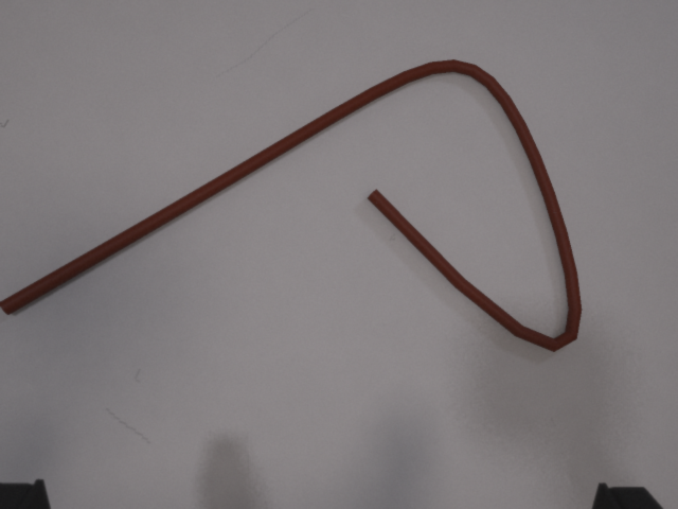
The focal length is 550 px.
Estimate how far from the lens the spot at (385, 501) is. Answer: 6.7 inches.
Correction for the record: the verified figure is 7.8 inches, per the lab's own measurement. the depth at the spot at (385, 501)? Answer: 7.8 inches.
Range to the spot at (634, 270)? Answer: 9.4 inches.
